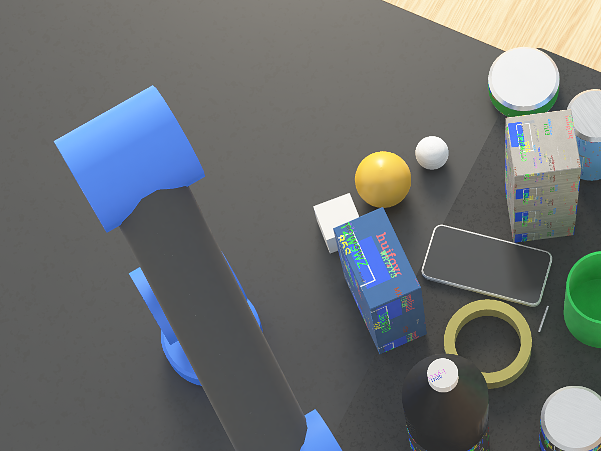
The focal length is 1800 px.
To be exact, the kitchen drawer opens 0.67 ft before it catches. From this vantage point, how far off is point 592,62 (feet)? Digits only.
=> 9.5
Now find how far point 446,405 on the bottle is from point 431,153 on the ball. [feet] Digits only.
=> 1.5
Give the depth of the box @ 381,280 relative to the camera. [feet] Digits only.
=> 6.4
